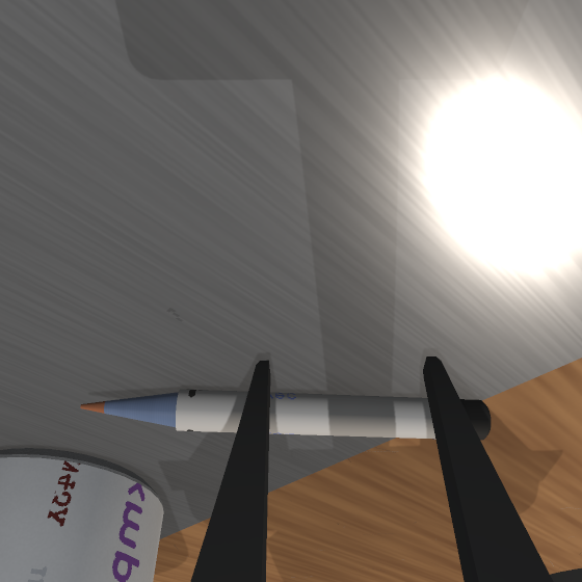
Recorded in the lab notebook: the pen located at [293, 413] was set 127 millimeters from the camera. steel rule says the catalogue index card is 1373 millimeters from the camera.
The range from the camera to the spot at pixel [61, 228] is 94 millimeters.
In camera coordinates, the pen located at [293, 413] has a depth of 127 millimeters.
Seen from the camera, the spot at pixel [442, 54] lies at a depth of 72 millimeters.
